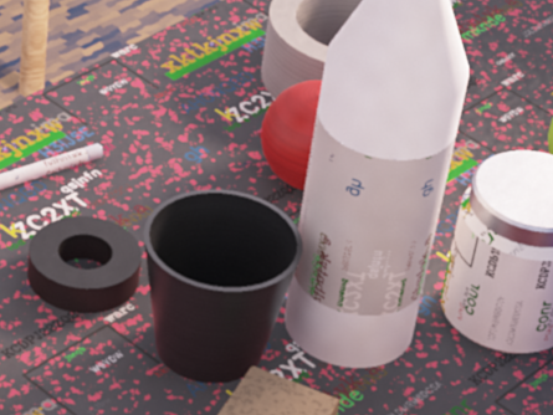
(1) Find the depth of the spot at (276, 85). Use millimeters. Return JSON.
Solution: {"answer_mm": 1405}
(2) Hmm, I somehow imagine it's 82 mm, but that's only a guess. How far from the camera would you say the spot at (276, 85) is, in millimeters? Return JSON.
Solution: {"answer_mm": 1405}
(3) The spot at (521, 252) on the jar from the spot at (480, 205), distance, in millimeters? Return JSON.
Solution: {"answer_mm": 35}
